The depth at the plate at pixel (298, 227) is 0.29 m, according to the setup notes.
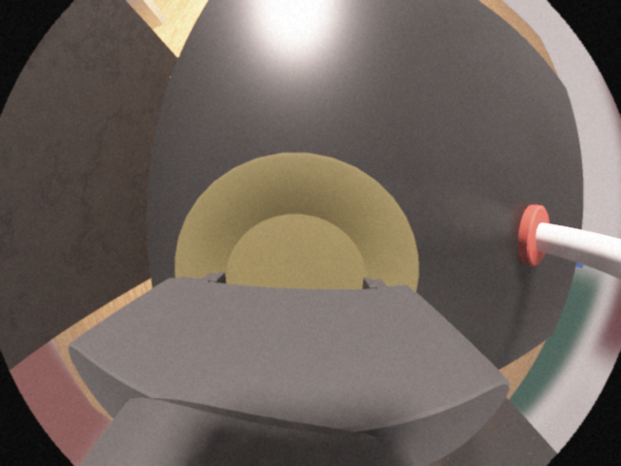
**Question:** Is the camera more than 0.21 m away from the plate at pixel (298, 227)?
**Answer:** Yes.

